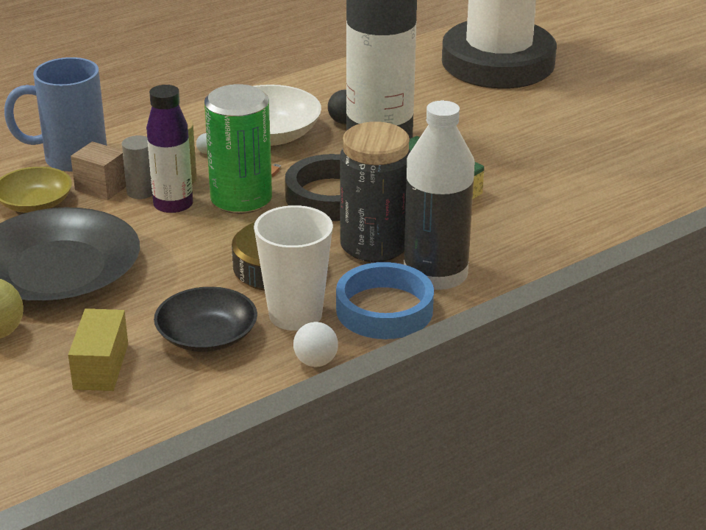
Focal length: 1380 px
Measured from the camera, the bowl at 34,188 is 148 centimeters away.
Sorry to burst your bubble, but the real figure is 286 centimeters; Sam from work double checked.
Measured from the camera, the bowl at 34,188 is 286 centimeters away.
